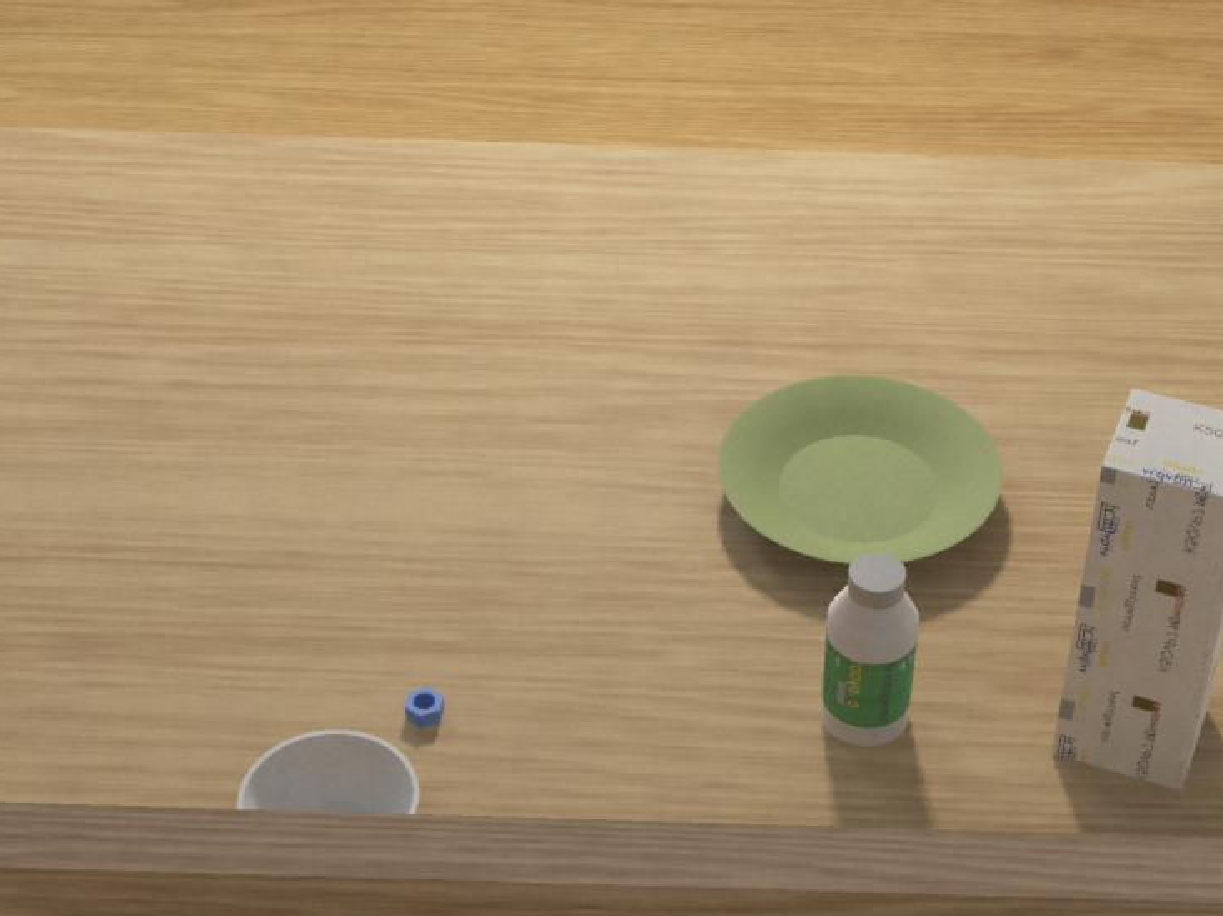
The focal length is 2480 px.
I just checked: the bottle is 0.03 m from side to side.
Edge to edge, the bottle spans 0.03 m.
